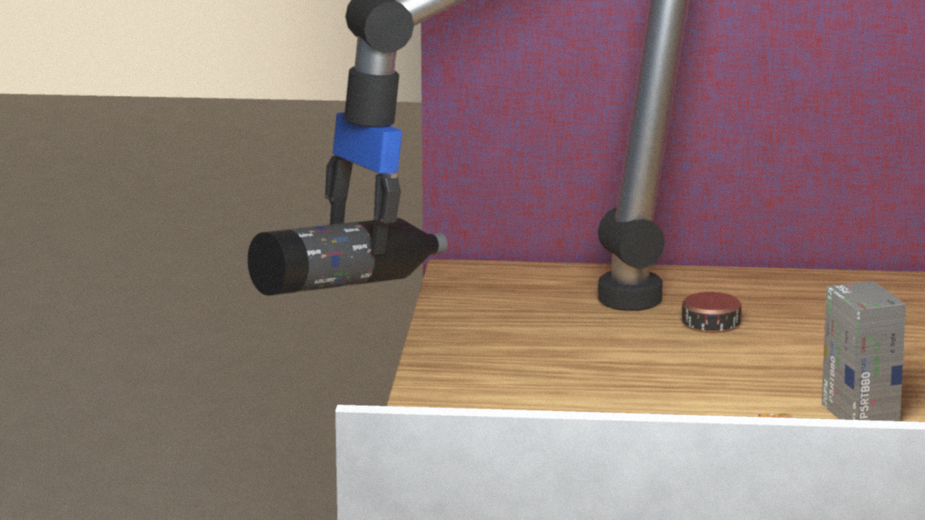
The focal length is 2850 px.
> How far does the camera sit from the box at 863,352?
3.7 m.
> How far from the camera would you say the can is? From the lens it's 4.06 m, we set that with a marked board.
4.06 m.
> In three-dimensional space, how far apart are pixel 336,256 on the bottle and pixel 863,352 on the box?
0.74 m.
